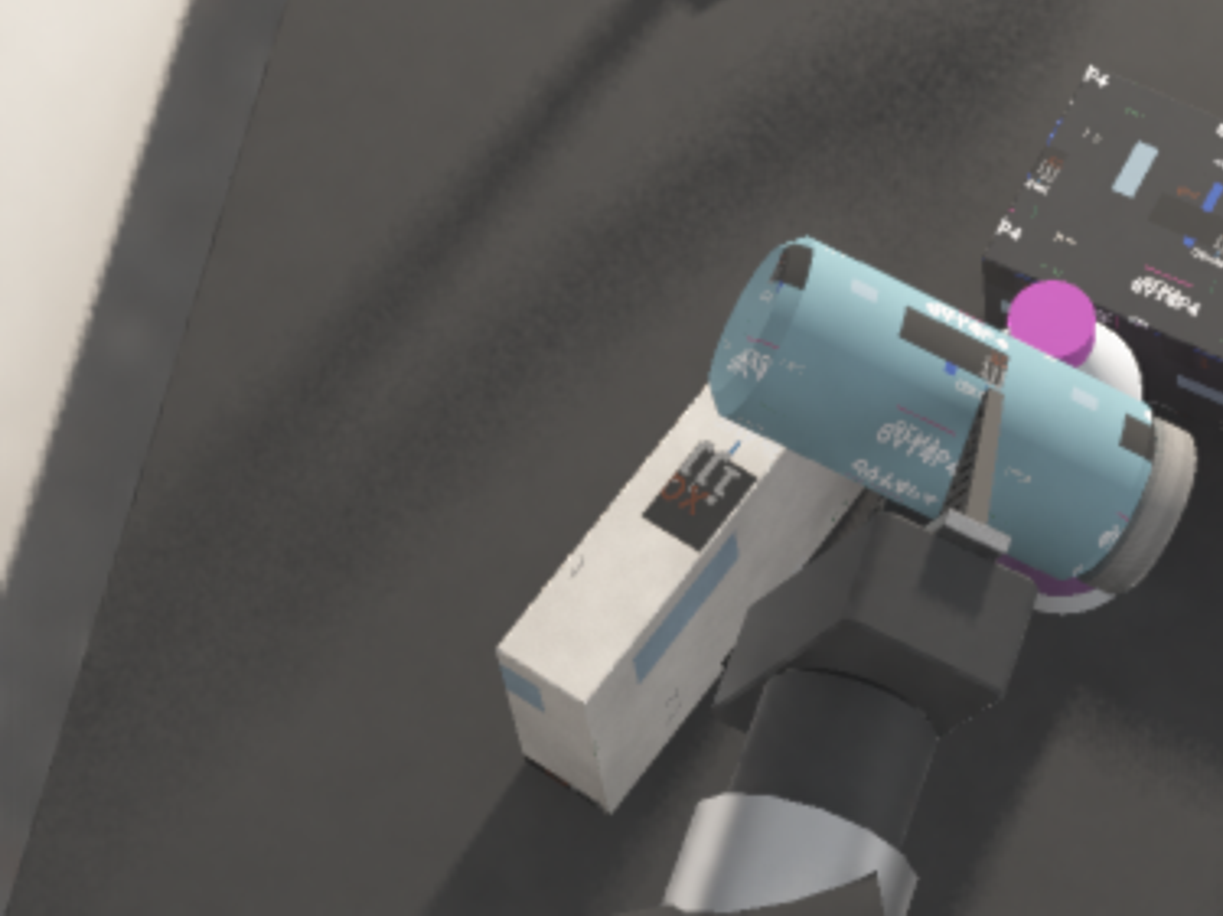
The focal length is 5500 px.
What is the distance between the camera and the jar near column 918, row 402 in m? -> ~1.76 m
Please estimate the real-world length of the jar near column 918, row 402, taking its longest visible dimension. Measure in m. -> ~0.16 m
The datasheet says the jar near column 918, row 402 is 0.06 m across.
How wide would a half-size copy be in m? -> 0.03 m
